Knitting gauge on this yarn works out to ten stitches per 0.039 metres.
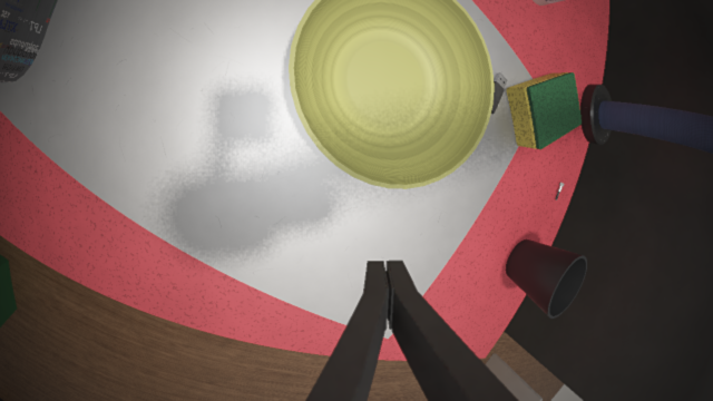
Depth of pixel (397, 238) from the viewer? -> 0.241 metres.
